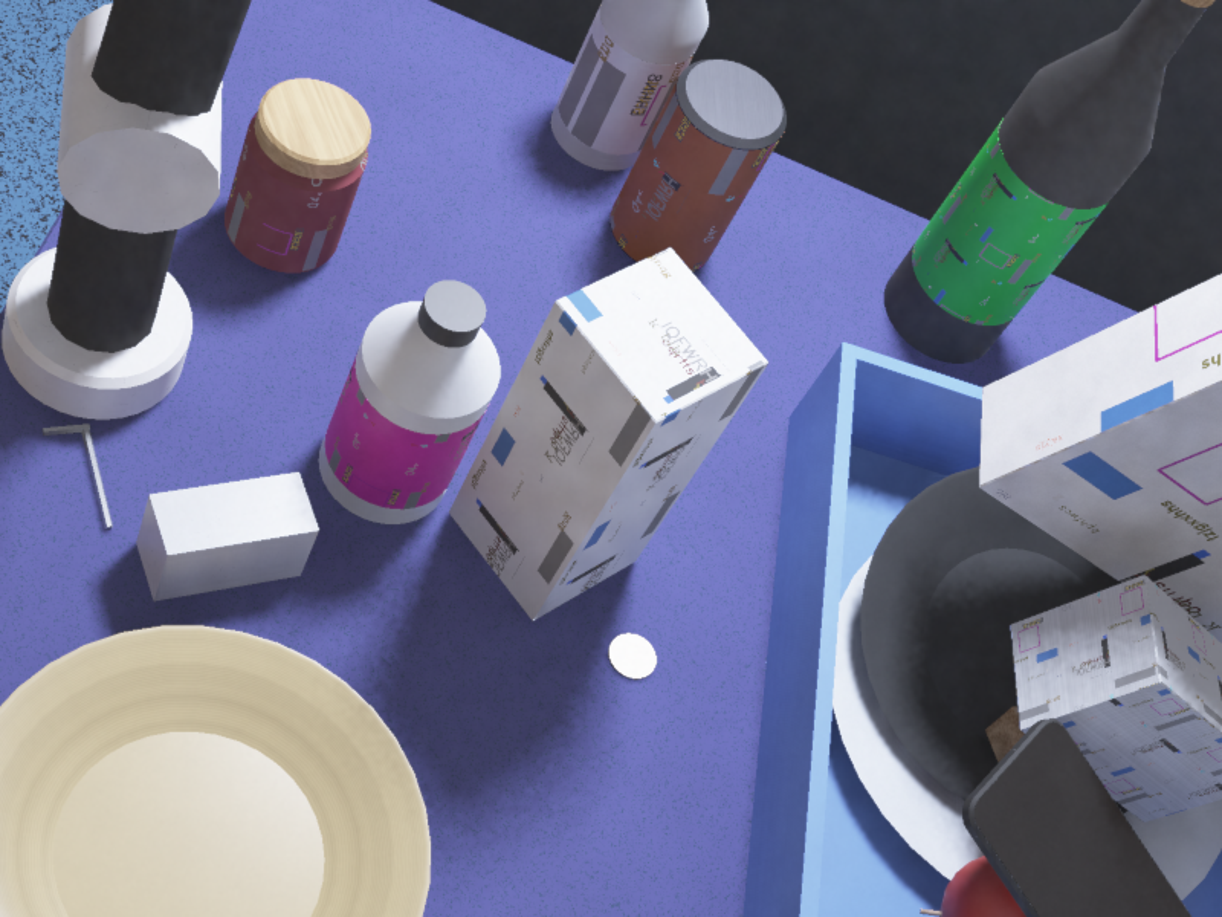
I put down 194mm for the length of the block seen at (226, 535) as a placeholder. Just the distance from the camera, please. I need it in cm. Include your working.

True size ≈ 8.5 cm
Endpoints: (139, 549), (315, 520)
Apparent size = √((315 − 139)² + (549 − 520)²) = 178 px
Focal length ≈ 2000 px
Distance from the camera = focal length × true size ÷ apparent size = 2000 × 8.5 ÷ 178 = 95.5 cm
